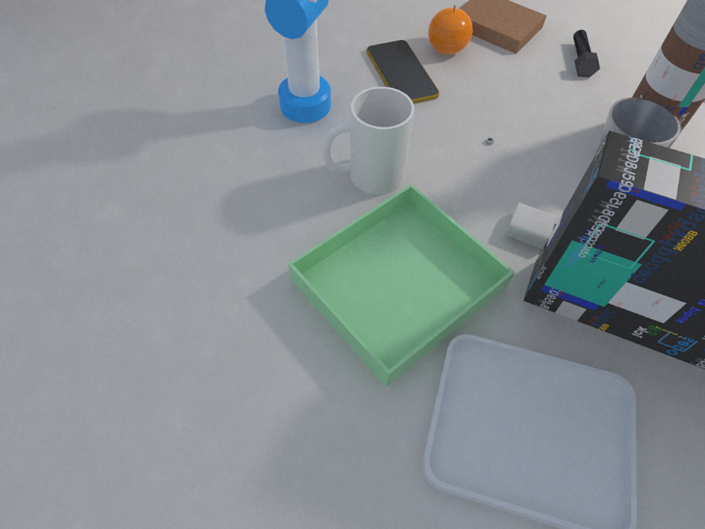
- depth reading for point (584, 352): 52.9 cm
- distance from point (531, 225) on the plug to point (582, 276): 11.6 cm
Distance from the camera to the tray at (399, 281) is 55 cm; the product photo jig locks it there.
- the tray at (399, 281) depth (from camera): 55 cm
